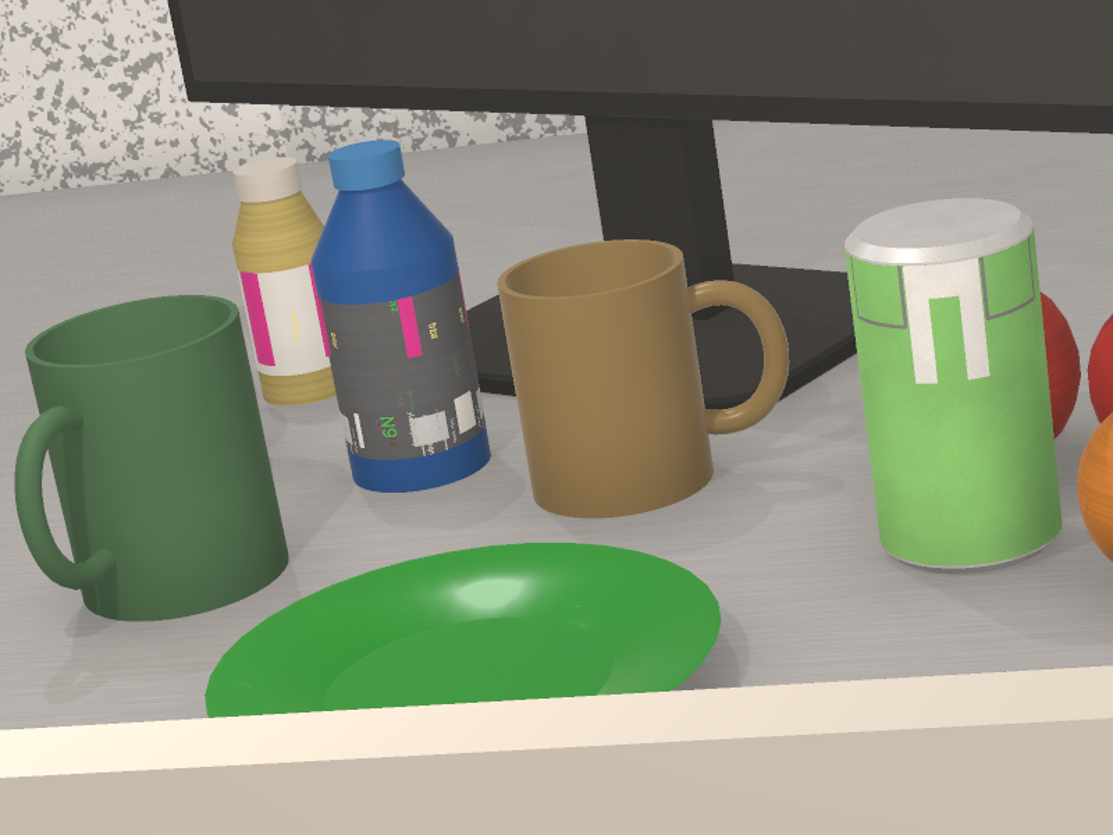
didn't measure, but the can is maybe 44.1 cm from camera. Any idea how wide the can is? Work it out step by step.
Distance ≈ 91.0 cm
Edges: (863, 397), (1047, 375)
Size in pixels = sqrt((1047 - 863)^2 + (397 - 375)^2) = 185 px
Focal length ≈ 2580 px
Physical size = distance * size in pixels / focal length = 91.0 * 185 / 2580 = 6.5 cm
